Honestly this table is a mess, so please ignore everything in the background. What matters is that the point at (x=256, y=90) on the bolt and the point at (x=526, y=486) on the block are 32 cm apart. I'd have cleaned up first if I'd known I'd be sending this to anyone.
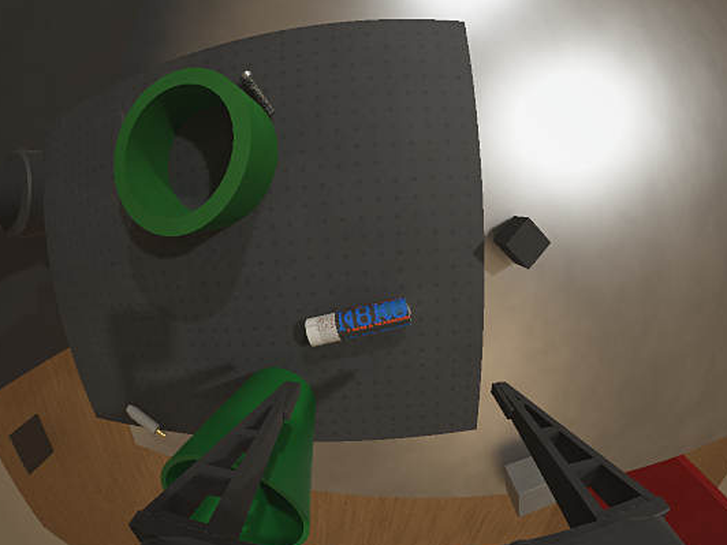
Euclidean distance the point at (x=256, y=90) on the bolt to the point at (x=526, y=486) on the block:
32 cm
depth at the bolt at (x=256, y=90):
16 cm
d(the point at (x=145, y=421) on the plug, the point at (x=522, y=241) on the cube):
30 cm
